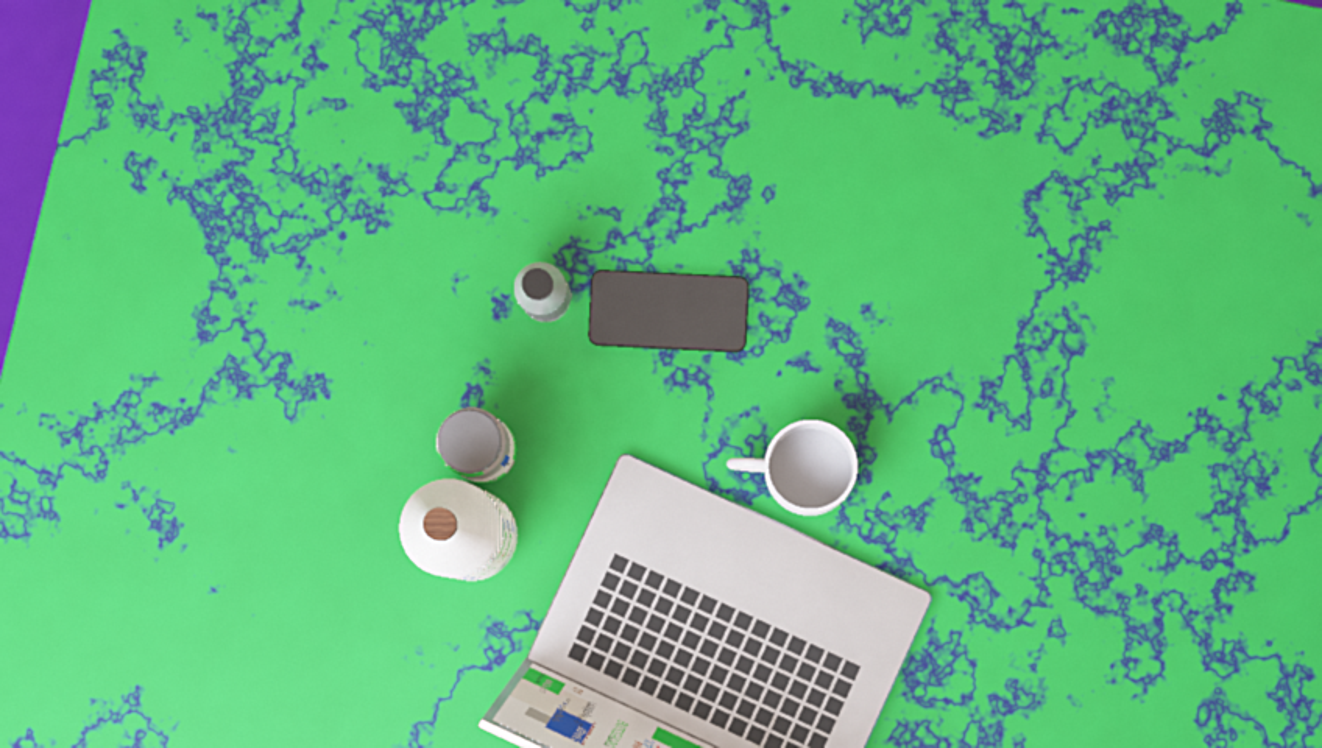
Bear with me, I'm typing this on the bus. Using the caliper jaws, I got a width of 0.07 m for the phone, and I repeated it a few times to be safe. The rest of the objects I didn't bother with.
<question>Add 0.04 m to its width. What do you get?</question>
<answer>0.11 m.</answer>
